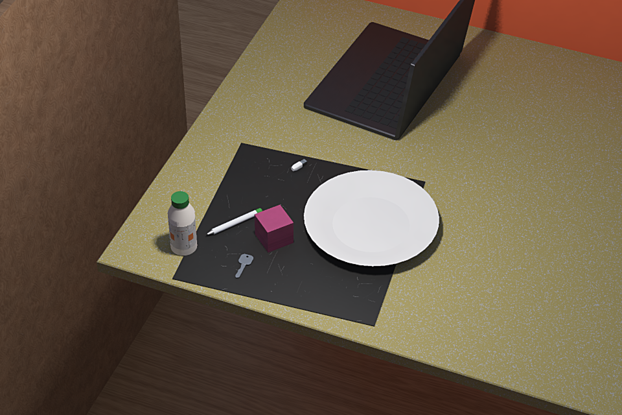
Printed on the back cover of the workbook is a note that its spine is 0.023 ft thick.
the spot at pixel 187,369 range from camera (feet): 11.2
